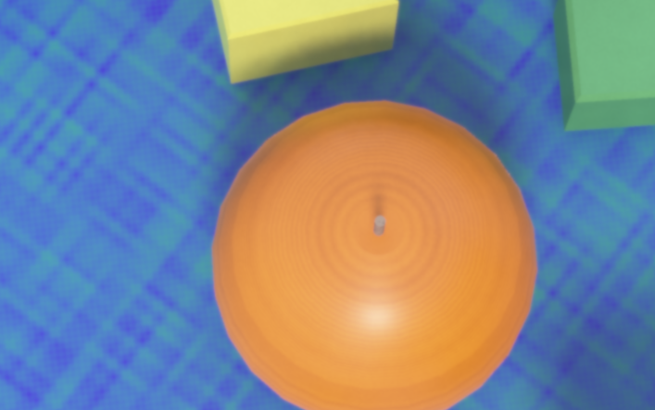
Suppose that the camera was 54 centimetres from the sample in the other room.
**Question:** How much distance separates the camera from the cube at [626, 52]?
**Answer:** Approximately 70.3 centimetres.

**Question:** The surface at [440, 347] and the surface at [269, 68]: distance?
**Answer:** Around 10.7 centimetres, point to point.

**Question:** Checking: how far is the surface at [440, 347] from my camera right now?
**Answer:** That's 65.4 centimetres.

